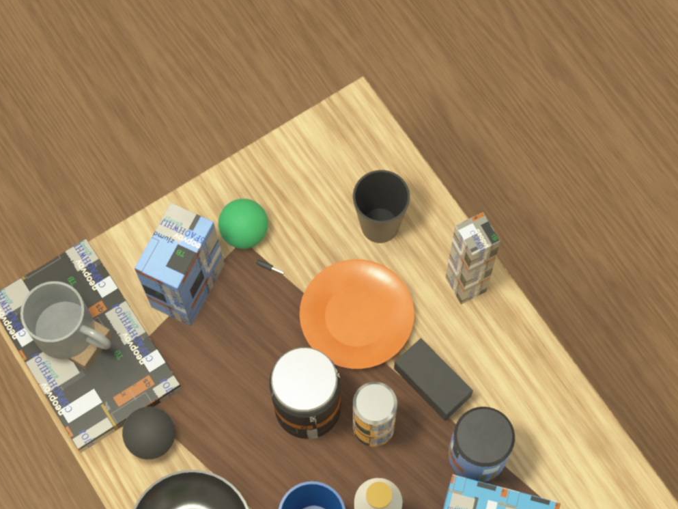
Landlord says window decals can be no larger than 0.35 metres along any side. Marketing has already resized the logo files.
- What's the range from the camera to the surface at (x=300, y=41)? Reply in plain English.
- The distance from the camera to the surface at (x=300, y=41) is 2.77 metres.
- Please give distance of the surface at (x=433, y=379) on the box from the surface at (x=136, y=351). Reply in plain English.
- The distance from the surface at (x=433, y=379) on the box to the surface at (x=136, y=351) is 0.38 metres.
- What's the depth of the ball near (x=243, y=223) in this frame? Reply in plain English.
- Relative to the camera, the ball near (x=243, y=223) sits at a depth of 1.89 metres.
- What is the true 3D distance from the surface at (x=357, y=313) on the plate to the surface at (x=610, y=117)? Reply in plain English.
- Straight-line distance, the surface at (x=357, y=313) on the plate to the surface at (x=610, y=117): 0.99 metres.
